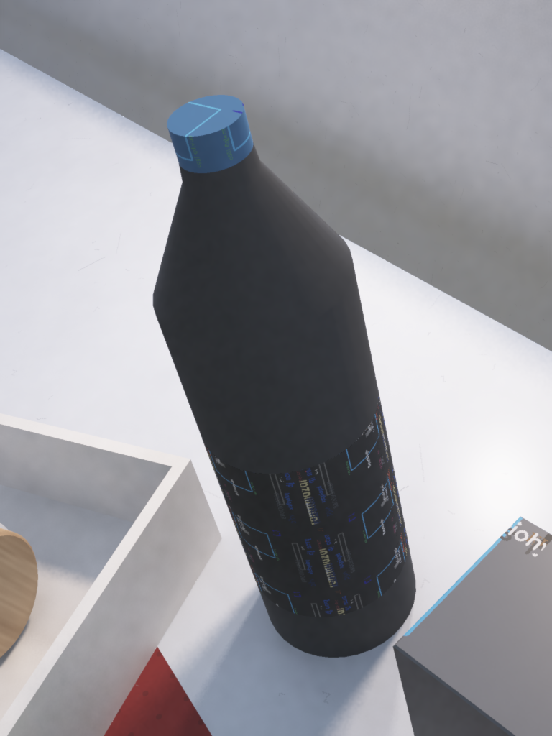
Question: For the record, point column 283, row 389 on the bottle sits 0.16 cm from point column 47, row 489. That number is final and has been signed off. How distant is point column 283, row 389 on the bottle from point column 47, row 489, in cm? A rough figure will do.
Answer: I think there's been a mix-up: it looks like 31 cm, not 0.16 cm.

